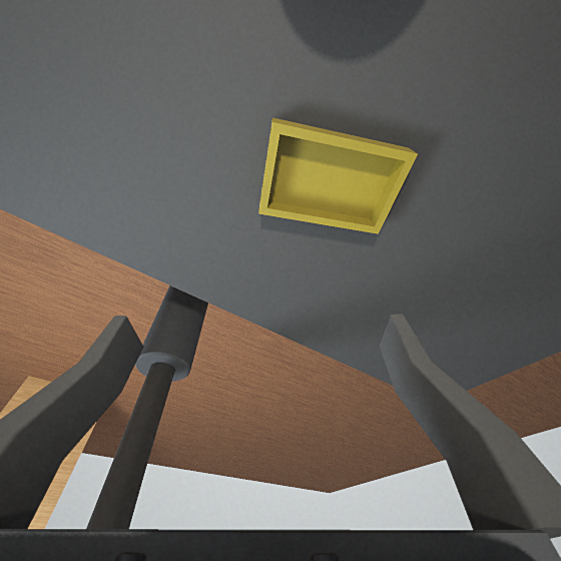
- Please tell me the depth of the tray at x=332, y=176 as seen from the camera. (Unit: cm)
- Around 25.6 centimeters.
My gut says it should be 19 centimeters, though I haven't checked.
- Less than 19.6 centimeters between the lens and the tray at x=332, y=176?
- No.
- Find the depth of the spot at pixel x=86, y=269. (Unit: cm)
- Around 142.5 centimeters.
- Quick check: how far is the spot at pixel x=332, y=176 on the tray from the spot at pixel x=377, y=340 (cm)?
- Around 29 centimeters.
